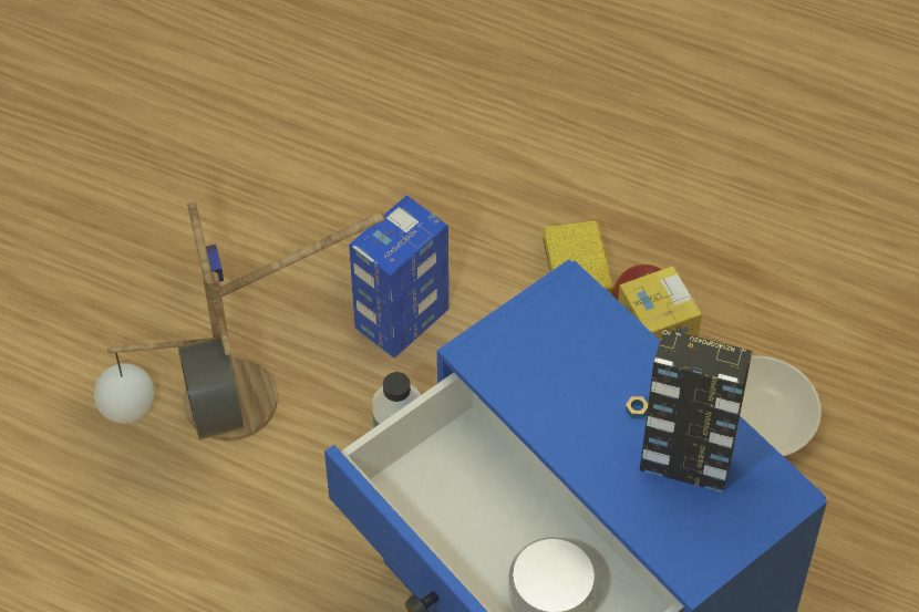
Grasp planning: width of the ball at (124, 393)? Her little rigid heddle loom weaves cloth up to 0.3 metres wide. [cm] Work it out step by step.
Distance ≈ 232.7 cm
Endpoints: (94, 393), (154, 393)
Span in pixels = 154 − 94 = 60 px
Focal length ≈ 2110 px
Real span = distance × span in pixels / focal length = 232.7 × 60 / 2110 = 6.6 cm
